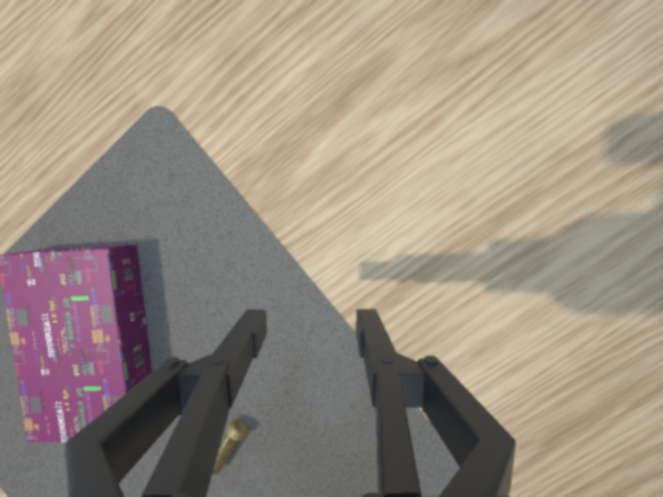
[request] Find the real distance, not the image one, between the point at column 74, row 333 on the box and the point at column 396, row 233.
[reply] 0.238 m
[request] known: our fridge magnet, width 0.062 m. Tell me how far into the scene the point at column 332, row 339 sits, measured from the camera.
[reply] 0.251 m
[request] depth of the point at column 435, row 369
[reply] 0.109 m
